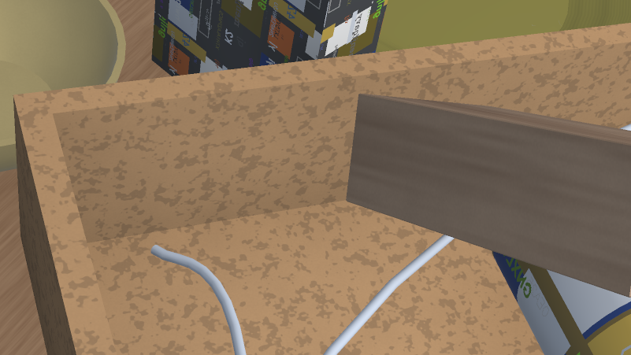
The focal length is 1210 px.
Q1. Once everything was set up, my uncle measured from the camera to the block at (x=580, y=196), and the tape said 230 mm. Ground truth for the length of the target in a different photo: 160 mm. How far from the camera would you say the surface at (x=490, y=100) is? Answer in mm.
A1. about 354 mm

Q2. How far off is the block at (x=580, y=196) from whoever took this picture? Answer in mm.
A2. 230 mm

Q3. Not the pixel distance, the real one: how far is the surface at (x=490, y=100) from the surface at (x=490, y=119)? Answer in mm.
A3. about 99 mm

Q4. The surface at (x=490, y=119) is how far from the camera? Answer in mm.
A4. about 256 mm

